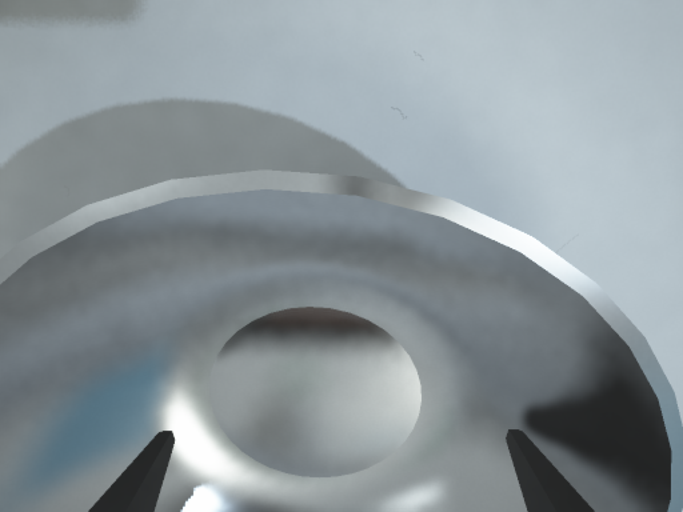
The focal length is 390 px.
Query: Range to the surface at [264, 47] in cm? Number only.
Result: 9.8
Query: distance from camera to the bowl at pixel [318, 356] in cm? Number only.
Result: 12.6
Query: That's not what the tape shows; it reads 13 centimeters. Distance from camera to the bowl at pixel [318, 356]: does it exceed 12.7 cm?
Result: Yes
